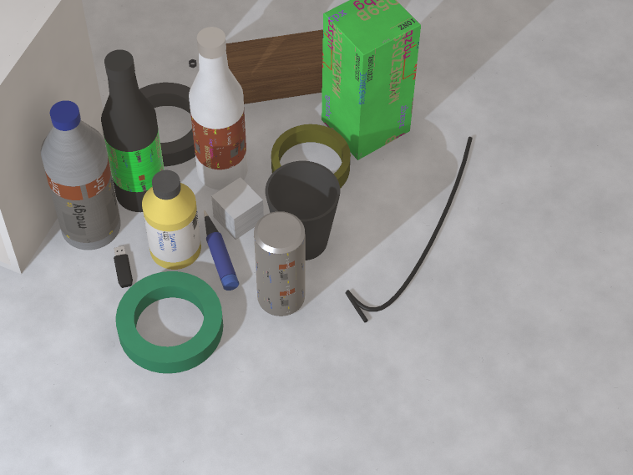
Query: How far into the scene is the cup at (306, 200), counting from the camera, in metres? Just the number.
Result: 1.5
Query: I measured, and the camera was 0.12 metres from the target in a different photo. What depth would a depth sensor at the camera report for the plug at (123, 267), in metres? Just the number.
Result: 1.5
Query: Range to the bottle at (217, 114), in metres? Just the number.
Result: 1.5
